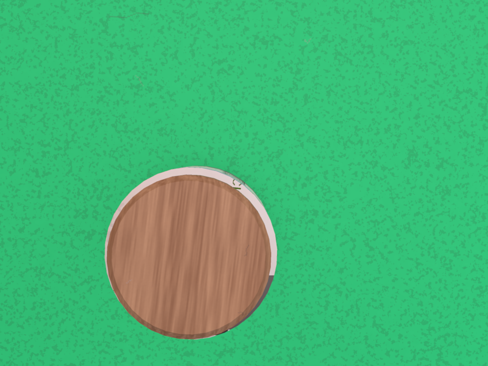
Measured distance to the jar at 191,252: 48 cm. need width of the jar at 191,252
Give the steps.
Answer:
Depth = 48.0 cm (from the question)
Edge pixels: (109, 279), (272, 227)
Apparent size = √((272 − 109)² + (279 − 227)²) = 171 px
Focal length ≈ 1340 px
Physical size = depth × apparent size / focal length = 48.0 × 171 / 1340 = 6.1 cm
